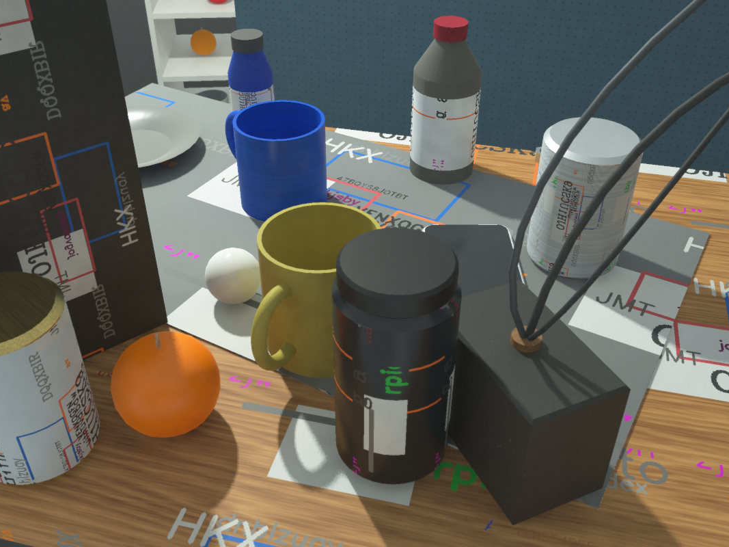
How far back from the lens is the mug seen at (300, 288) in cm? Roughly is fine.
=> roughly 50cm
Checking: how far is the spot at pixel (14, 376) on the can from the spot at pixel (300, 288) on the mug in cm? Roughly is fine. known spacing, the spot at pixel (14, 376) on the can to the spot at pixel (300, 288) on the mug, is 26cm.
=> 26cm
